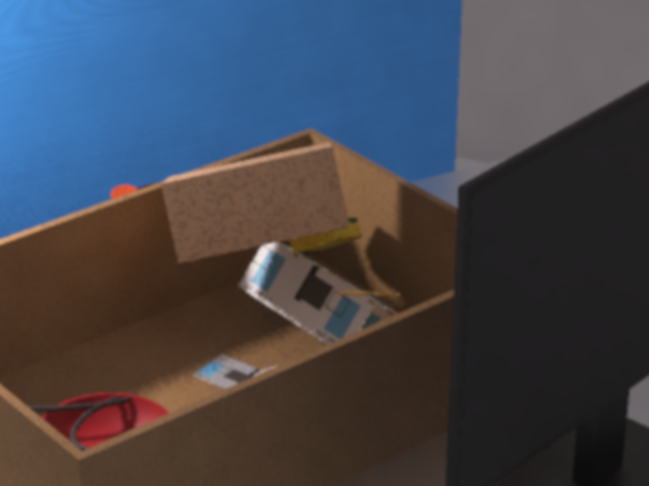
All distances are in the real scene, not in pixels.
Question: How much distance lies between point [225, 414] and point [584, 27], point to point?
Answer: ~9.1 ft

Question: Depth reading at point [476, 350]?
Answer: ~5.9 ft

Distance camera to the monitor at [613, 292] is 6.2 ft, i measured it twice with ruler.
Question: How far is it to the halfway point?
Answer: 3.1 ft

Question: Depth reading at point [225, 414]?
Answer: ~6.2 ft

